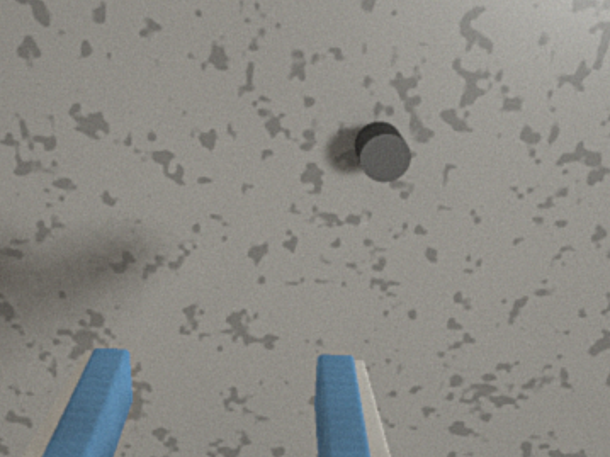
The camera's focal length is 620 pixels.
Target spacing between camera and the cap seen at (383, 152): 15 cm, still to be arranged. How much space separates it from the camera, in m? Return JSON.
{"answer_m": 0.188}

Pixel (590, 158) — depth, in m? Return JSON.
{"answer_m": 0.208}

